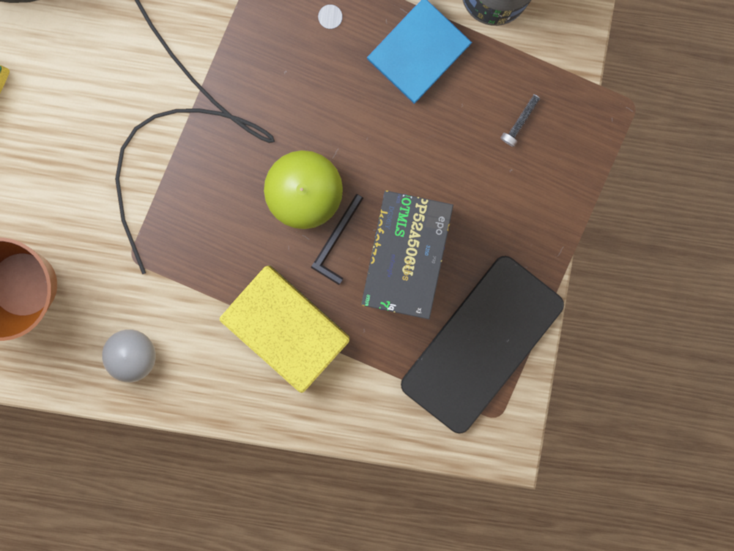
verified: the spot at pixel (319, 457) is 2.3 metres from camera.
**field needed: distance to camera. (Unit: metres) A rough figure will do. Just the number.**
2.3

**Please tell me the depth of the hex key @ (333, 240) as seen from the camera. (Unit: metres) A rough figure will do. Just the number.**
1.6

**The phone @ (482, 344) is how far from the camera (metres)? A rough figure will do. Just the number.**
1.6

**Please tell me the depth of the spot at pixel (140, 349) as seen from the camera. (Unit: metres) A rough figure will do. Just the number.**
1.5

